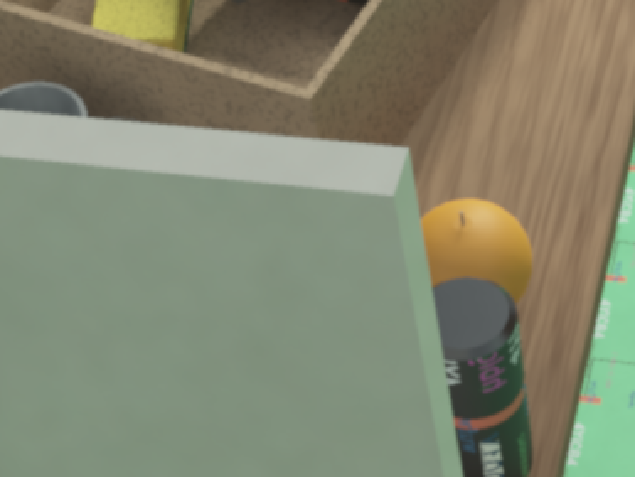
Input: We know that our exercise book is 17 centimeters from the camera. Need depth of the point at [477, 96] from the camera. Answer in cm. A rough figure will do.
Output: Roughly 121 centimeters
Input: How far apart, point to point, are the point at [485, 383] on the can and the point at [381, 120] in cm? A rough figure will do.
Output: Roughly 27 centimeters
